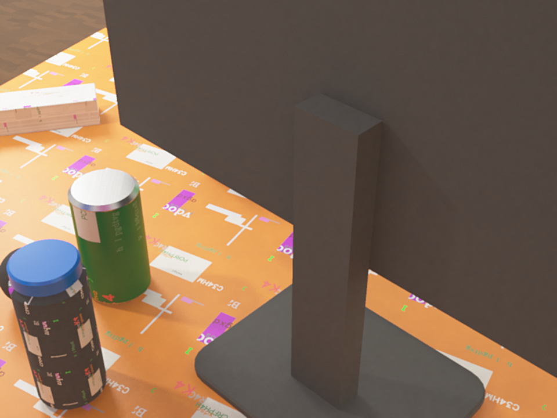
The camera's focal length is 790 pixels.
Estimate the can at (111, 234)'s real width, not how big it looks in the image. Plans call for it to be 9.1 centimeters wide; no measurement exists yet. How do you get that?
Depth ~ 74.4 cm
Endpoints: (77, 242), (144, 231)
Size in pixels = sqrt((144 - 77)**2 + (242 - 231)**2) = 68 px
Actual size = depth * size in pixels / focal length = 74.4 * 68 / 790 = 6.4 cm
